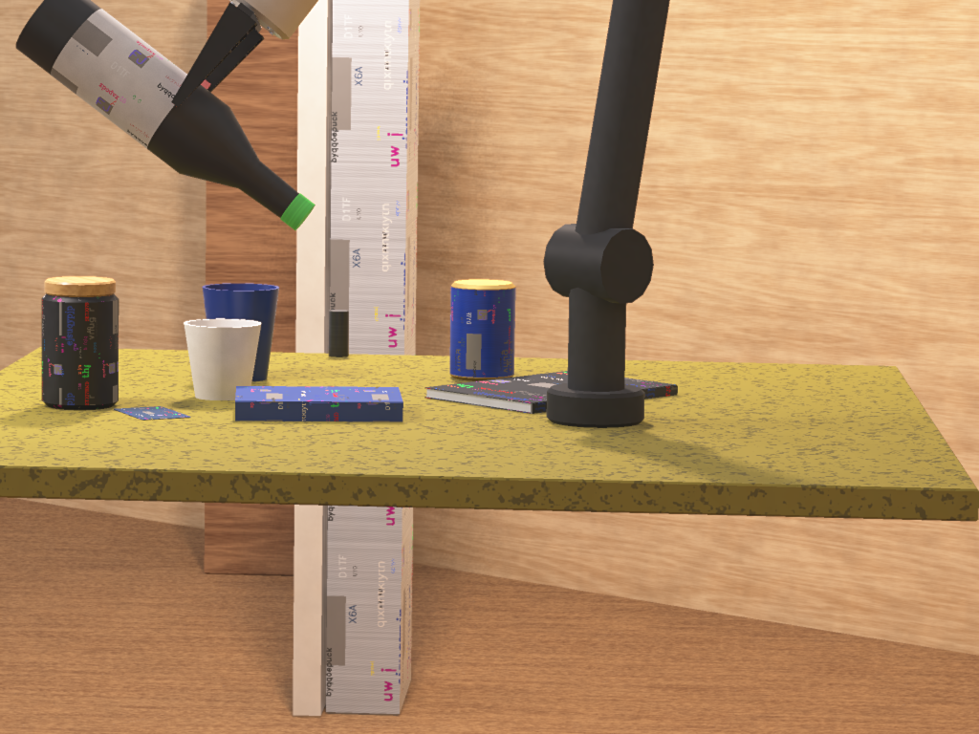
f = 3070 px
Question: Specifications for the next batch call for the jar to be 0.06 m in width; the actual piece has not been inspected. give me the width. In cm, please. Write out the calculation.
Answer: Depth ~ 320.5 cm
Edge pixels: (42, 343), (118, 343)
Span in the image = 118 - 42 = 76 px
Actual span = depth * span in the image / focal length = 320.5 * 76 / 3070 = 7.9 cm
